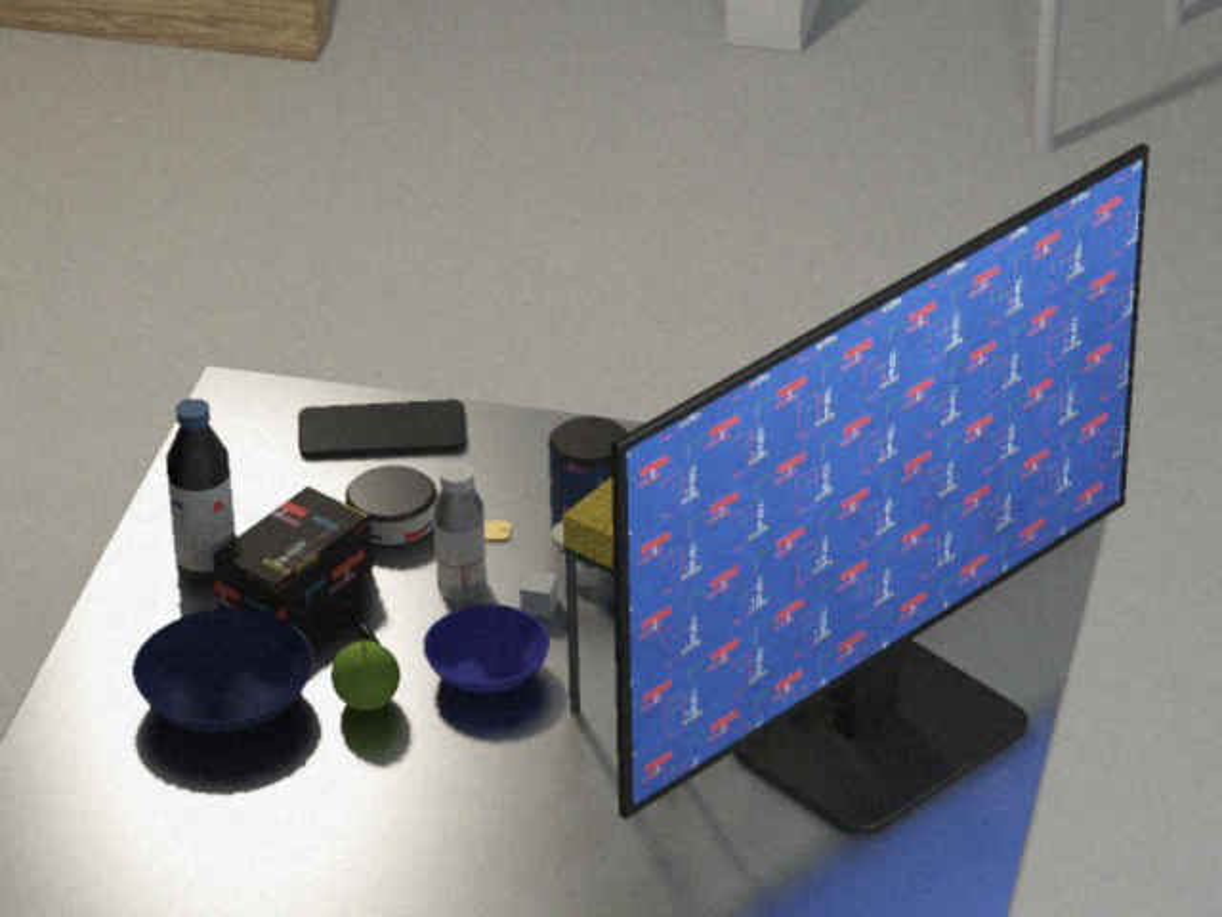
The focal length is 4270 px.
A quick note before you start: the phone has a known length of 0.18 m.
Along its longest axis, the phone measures 0.18 m.
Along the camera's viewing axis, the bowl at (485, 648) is 4.29 m out.
